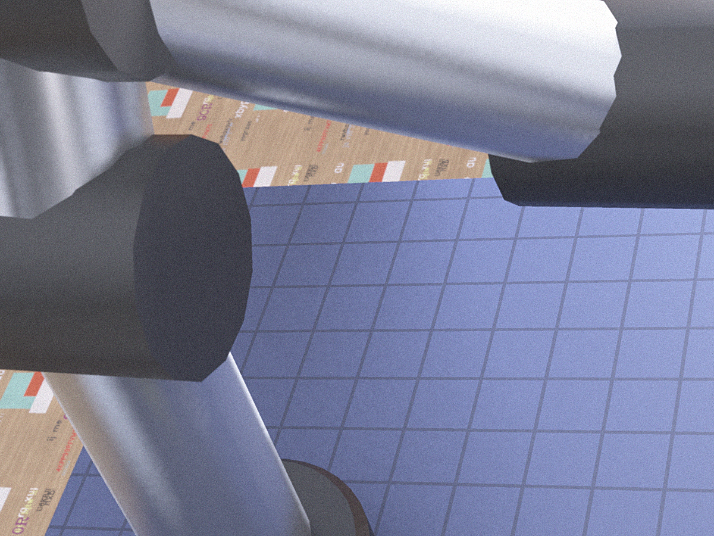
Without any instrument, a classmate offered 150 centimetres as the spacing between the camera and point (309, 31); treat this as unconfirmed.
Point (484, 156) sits 209.3 centimetres from the camera.
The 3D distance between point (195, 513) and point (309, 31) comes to 16.2 centimetres.
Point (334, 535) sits 60.1 centimetres from the camera.
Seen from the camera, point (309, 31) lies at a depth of 48.2 centimetres.
